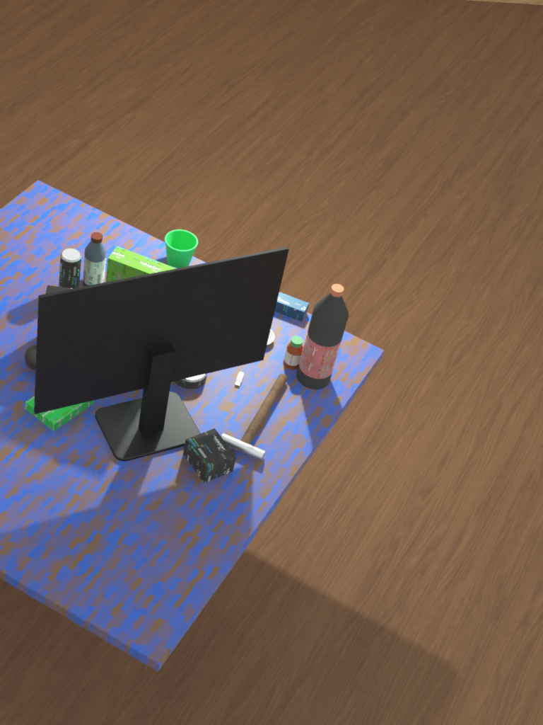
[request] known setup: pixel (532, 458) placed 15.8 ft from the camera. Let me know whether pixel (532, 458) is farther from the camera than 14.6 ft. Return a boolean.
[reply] True
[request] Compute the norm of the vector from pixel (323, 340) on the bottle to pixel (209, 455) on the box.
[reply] 1.6 ft
